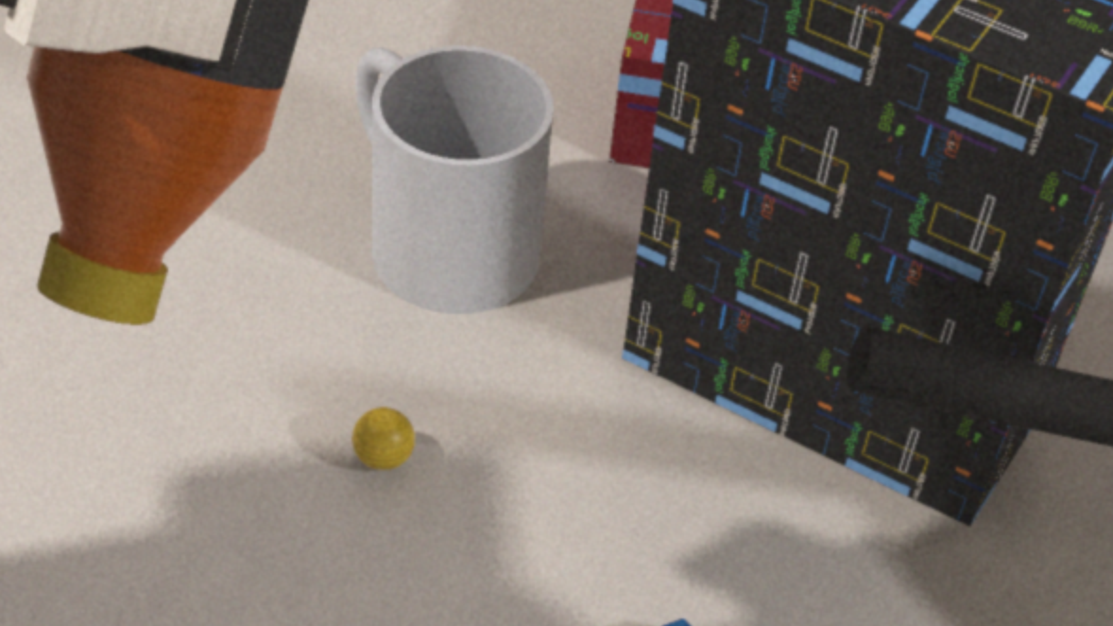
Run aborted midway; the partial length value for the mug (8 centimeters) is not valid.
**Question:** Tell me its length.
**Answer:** Approx. 10.9 centimeters.

